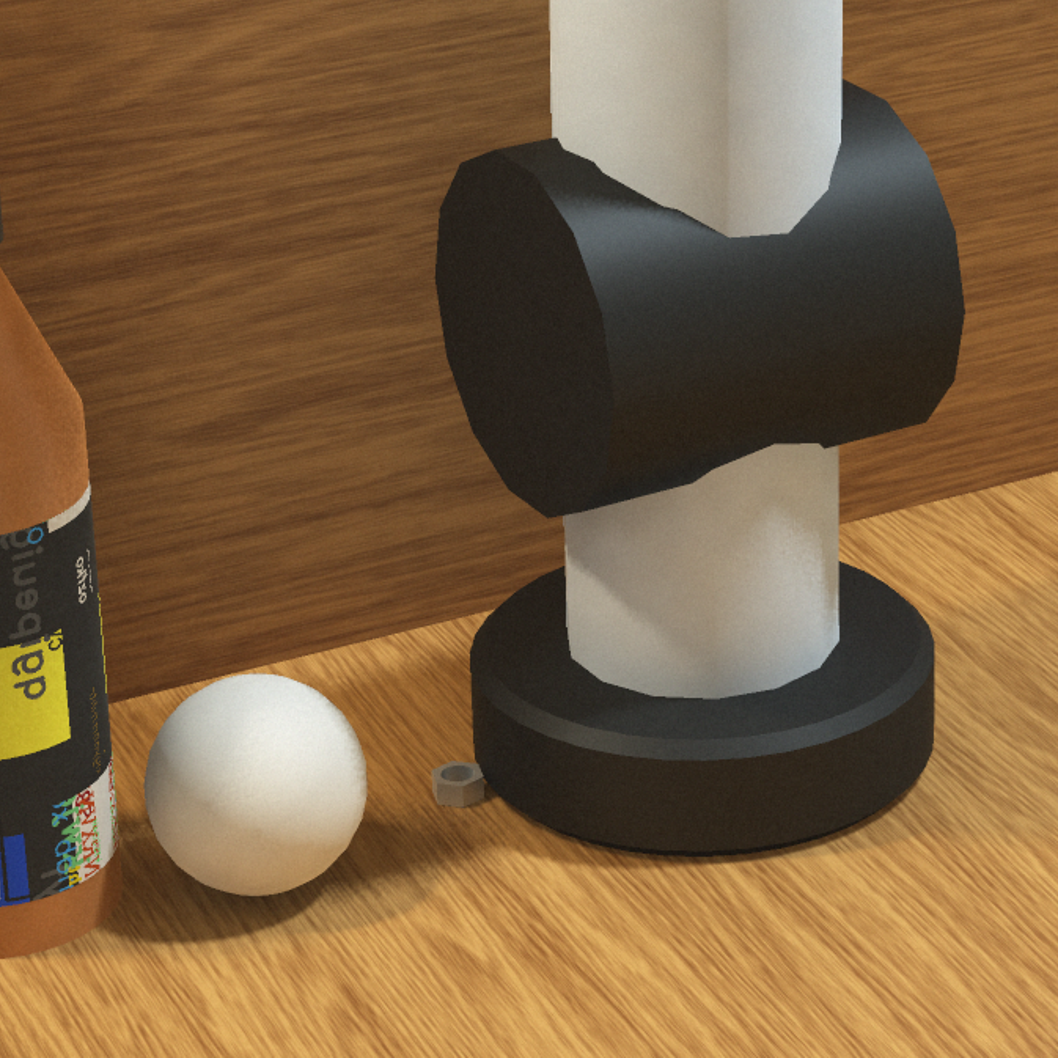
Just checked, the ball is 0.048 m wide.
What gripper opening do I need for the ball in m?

The true width of the ball is 0.048 m.

